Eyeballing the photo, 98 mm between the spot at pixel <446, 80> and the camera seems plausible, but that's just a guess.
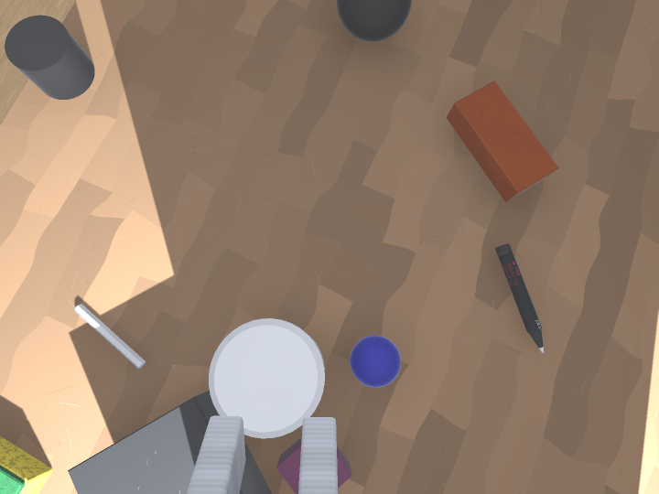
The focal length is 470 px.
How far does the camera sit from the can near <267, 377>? Somewhere near 261 mm.
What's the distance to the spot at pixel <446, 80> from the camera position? I'd estimate 436 mm.
